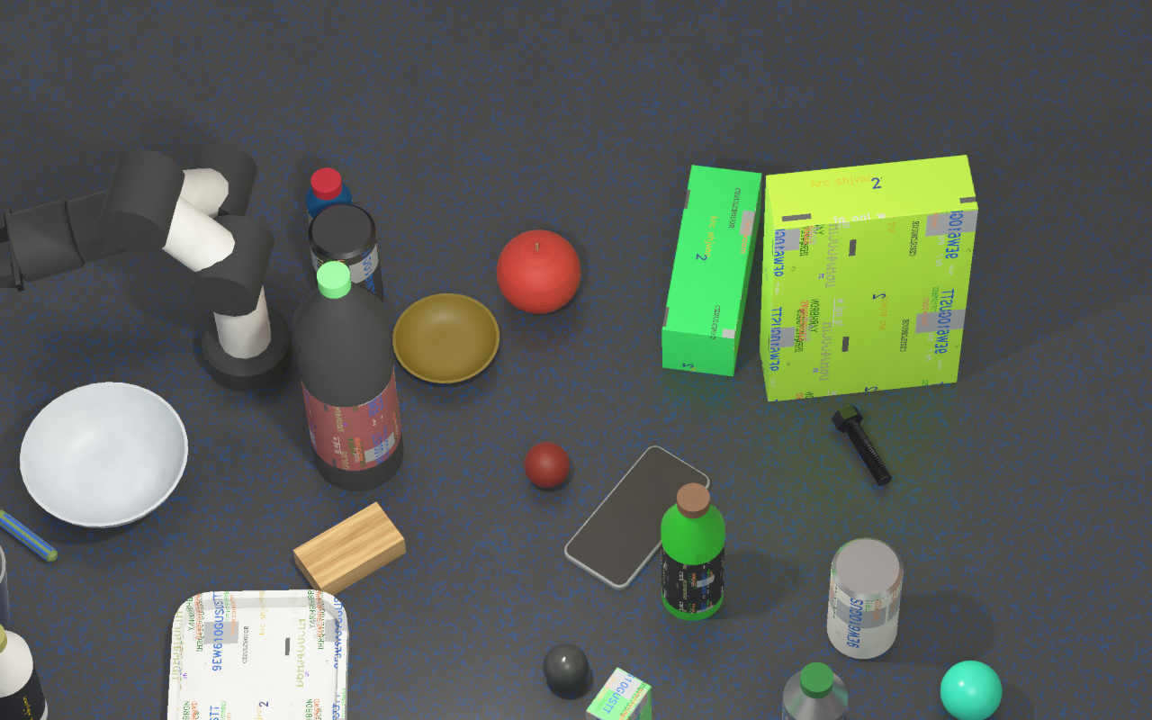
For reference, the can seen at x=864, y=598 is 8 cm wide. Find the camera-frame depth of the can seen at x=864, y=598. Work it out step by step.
Actual span ≈ 8.0 cm (as stated)
Edges: (829, 595), (899, 601)
Apparent span = √((899 - 829)² + (601 - 595)²) = 70 px
Focal length ≈ 3590 px
Depth = focal length × actual span / apparent span = 3590 × 8.0 / 70 = 410.3 cm
